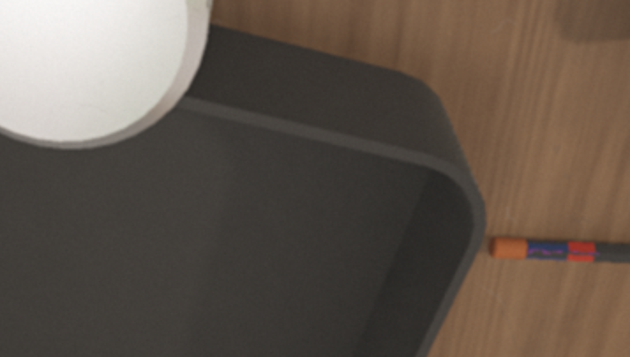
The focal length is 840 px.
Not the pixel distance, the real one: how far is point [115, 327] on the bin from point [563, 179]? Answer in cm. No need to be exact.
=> About 20 centimetres.
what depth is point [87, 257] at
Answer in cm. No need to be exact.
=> About 35 centimetres.
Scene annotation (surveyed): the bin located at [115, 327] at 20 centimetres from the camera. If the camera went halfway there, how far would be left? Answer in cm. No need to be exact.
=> 10 centimetres.
